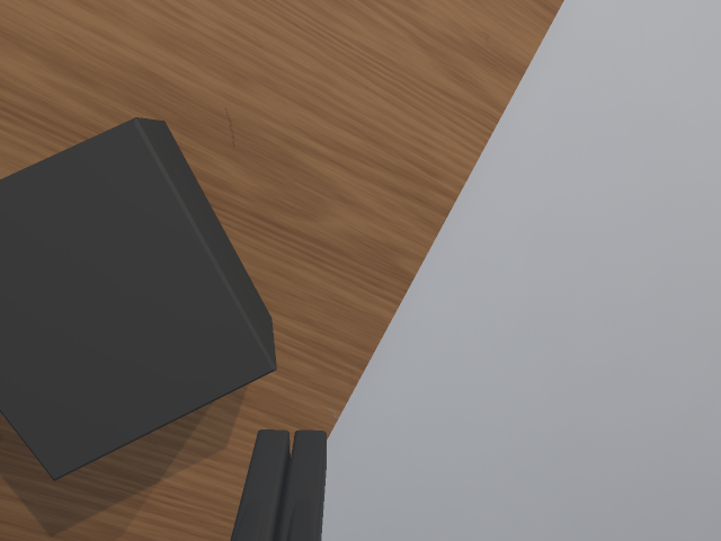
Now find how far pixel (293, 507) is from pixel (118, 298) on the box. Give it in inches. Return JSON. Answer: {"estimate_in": 2.6}
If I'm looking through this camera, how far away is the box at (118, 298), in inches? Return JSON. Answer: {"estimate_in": 4.7}
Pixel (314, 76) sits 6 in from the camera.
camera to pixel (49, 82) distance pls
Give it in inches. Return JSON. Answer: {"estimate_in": 5.5}
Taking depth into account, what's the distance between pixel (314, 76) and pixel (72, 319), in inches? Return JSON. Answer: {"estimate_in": 3.5}
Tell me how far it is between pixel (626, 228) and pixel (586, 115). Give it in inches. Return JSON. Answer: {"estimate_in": 1.7}
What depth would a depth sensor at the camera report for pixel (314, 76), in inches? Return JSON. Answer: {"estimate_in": 6}
